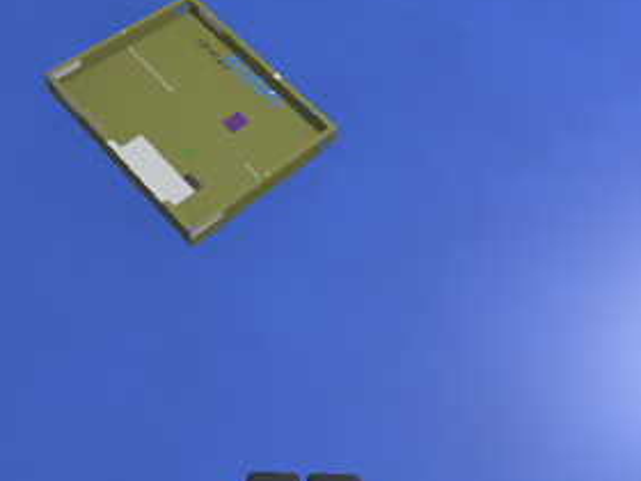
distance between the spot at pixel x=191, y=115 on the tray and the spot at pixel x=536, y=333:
7.3 in
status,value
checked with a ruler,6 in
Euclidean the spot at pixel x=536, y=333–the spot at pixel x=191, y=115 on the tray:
6 in
